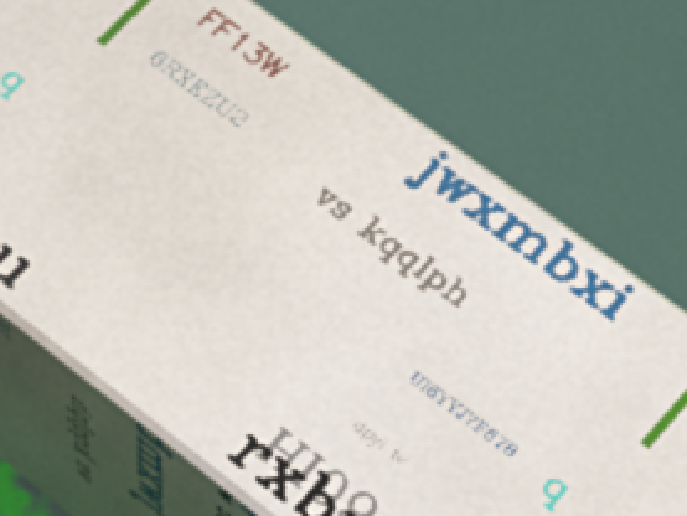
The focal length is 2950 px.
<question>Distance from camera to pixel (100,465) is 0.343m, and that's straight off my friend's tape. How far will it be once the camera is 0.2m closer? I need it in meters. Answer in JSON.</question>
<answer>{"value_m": 0.143}</answer>
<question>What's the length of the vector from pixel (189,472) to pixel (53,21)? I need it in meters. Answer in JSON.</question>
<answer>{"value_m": 0.059}</answer>
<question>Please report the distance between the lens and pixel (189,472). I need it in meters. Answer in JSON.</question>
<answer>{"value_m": 0.324}</answer>
